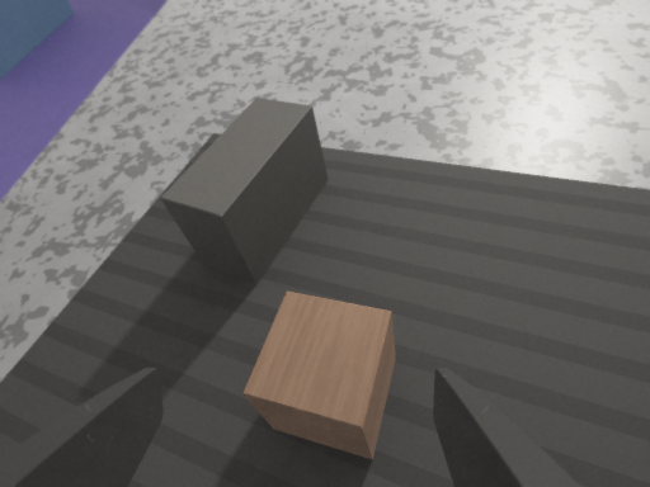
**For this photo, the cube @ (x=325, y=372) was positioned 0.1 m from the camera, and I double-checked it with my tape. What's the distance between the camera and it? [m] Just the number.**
0.1

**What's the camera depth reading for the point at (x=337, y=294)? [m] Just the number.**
0.148

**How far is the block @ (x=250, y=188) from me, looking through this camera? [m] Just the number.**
0.137

